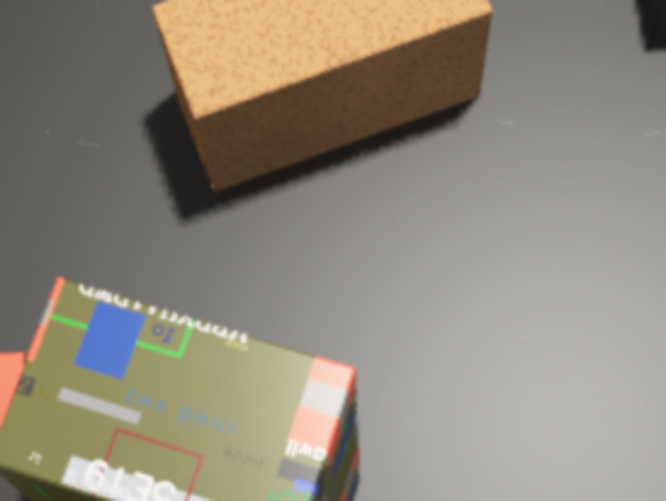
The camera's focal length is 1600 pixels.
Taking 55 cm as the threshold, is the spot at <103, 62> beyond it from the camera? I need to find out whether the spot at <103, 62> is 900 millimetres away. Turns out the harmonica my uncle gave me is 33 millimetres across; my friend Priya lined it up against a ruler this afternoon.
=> yes
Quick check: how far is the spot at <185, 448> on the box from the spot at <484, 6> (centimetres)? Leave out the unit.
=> 22.8
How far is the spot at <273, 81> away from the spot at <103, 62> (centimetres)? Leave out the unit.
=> 11.7
